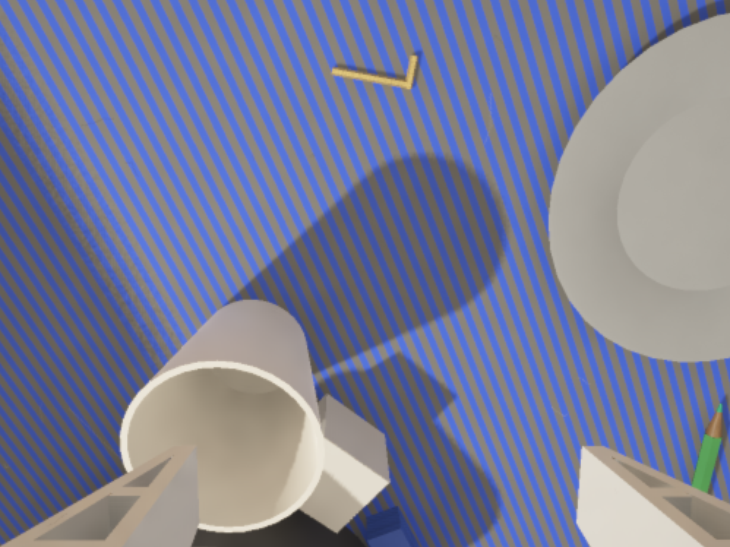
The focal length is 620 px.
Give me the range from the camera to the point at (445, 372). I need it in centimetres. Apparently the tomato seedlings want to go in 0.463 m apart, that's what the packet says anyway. 37.9
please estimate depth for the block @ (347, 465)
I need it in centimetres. 34.3
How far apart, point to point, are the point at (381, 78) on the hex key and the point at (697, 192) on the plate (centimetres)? 18.3
